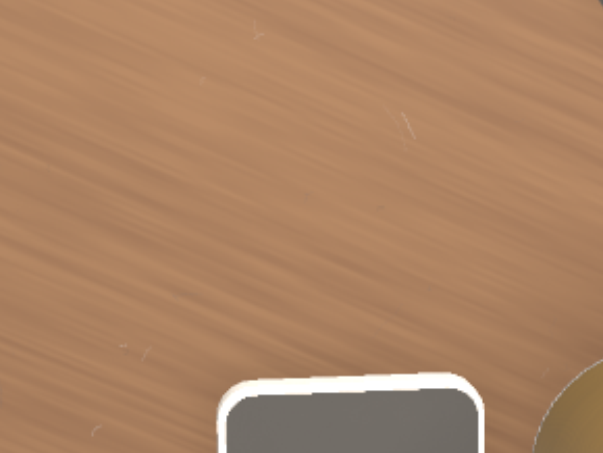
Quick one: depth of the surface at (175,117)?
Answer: 29.3 cm
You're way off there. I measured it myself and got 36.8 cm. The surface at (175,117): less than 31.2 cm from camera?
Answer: No
